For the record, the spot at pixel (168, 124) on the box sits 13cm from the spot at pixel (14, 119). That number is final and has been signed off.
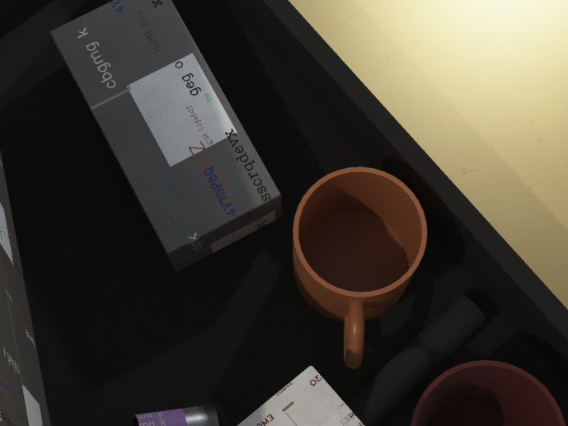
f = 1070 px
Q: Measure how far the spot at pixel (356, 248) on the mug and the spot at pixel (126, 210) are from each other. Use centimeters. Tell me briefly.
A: It comes to 15.9 centimetres.
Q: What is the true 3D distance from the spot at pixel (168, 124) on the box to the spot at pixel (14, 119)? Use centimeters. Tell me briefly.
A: 13 centimetres, going by the figure you gave.
